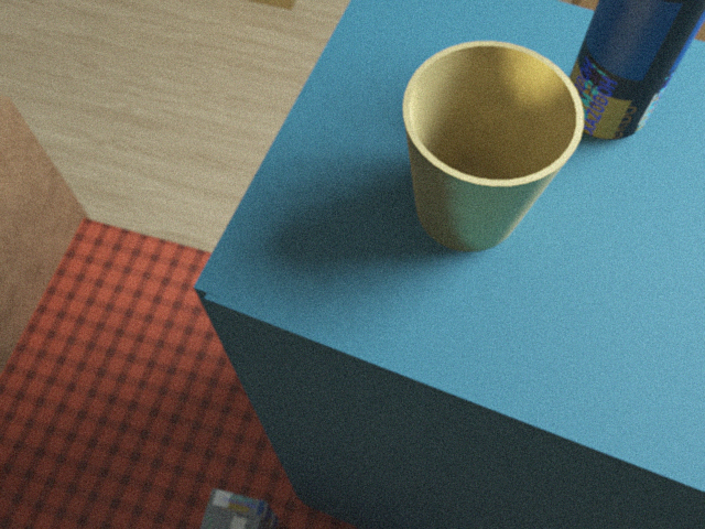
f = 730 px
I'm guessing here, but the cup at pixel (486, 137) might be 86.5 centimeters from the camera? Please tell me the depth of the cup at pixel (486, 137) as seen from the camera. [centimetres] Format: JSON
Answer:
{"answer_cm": 41.4}
